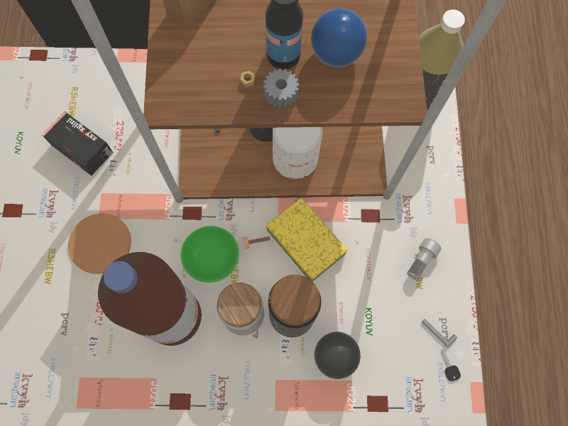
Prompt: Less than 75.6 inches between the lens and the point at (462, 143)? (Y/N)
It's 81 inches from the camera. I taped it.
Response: N.

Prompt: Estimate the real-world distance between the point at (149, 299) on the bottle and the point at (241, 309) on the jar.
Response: 8 inches.

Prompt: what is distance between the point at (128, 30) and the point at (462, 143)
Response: 47.9 inches.

